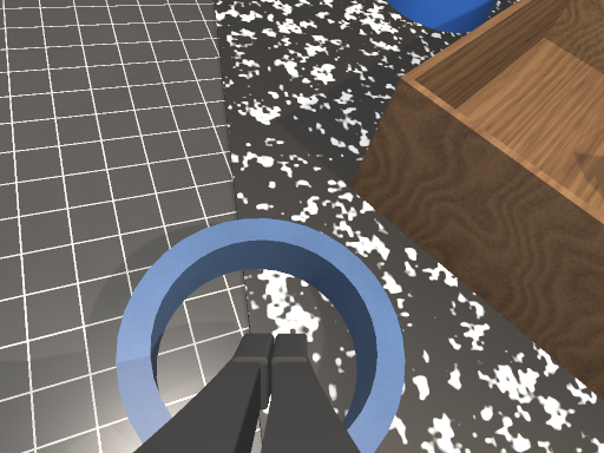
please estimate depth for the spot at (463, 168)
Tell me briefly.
Depth: 169 millimetres.
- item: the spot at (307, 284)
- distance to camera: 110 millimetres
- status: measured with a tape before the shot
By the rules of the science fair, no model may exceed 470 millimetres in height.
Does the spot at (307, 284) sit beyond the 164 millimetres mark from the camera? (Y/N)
N
